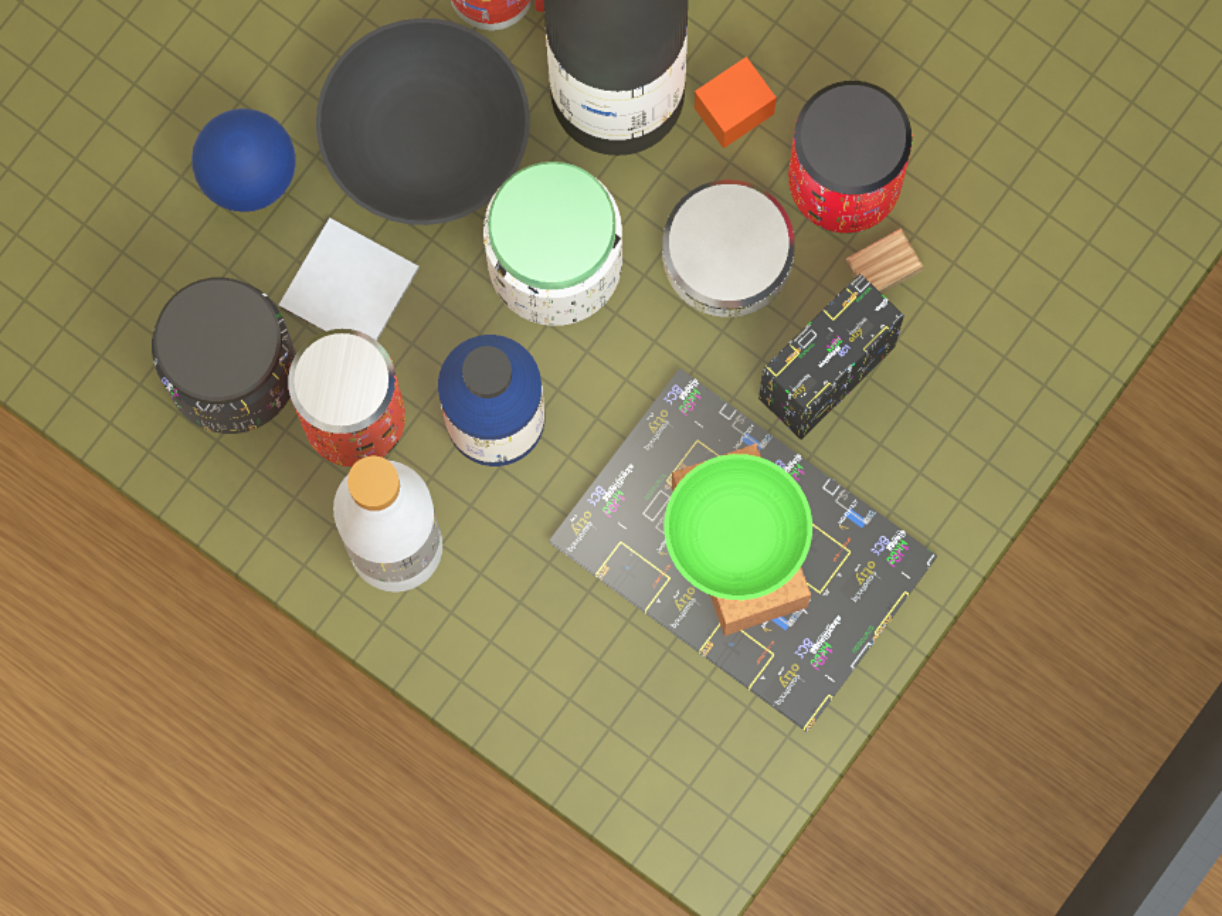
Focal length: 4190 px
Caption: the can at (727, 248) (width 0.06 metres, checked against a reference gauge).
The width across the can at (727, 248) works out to 0.06 metres.
